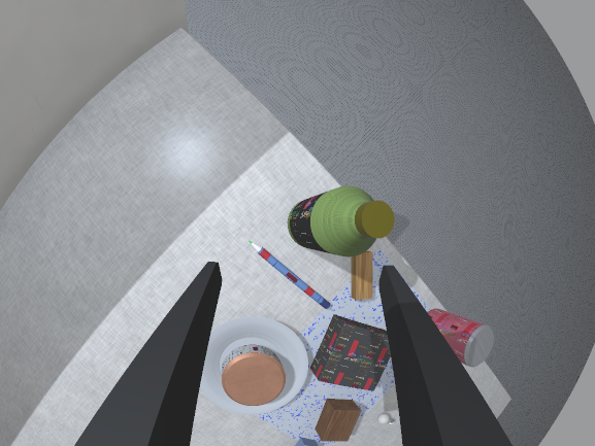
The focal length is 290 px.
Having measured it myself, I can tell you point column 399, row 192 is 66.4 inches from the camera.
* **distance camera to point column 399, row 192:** 66.4 inches.
